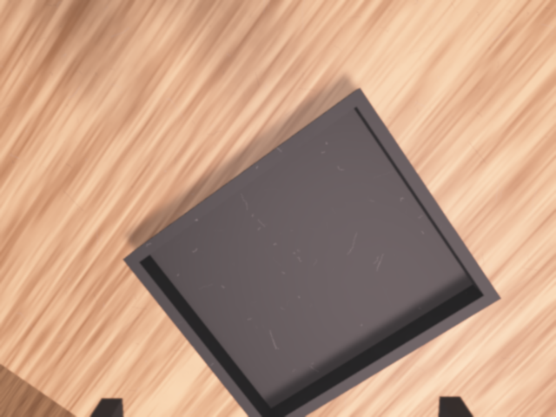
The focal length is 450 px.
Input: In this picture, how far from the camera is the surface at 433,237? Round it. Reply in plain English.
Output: The z-distance from the camera to the surface at 433,237 is 28cm.
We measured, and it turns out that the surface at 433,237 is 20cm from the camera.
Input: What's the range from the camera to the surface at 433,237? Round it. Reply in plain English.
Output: The surface at 433,237 sits 20cm from the camera.
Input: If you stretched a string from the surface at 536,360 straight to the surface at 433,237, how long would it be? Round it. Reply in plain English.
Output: The Euclidean distance from the surface at 536,360 to the surface at 433,237 measures 8cm.
